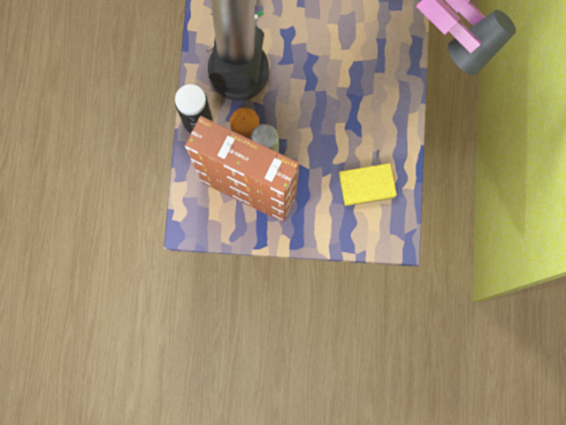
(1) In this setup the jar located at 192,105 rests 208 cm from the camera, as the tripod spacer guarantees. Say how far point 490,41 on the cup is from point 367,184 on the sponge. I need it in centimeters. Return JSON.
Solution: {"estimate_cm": 54}
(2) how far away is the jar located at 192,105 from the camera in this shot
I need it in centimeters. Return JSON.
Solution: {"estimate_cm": 208}
